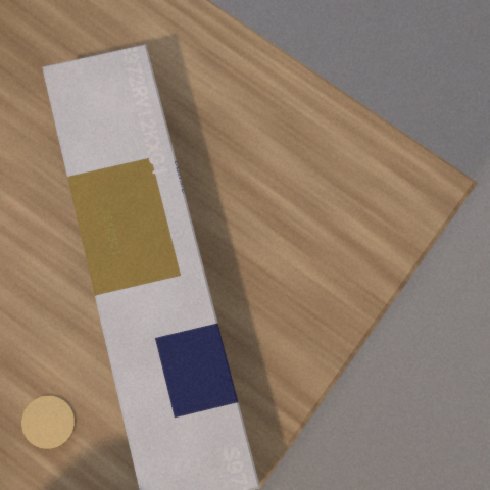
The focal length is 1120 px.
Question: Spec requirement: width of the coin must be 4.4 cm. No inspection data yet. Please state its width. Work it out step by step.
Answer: Distance from the camera ≈ 45.6 cm
Endpoints: (21, 422), (74, 422)
Span in the image = 74 − 21 = 53 px
Real span = distance from the camera × span in the image ÷ focal length = 45.6 × 53 ÷ 1120 = 2.2 cm
